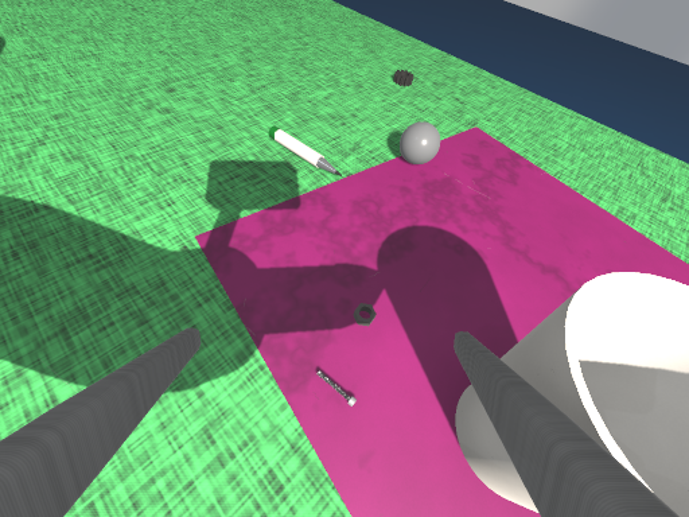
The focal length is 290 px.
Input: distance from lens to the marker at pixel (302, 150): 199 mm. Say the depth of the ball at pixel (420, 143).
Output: It's 195 mm away.
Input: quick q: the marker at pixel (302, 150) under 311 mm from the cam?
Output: yes
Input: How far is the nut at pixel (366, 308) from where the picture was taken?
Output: It's 140 mm away.
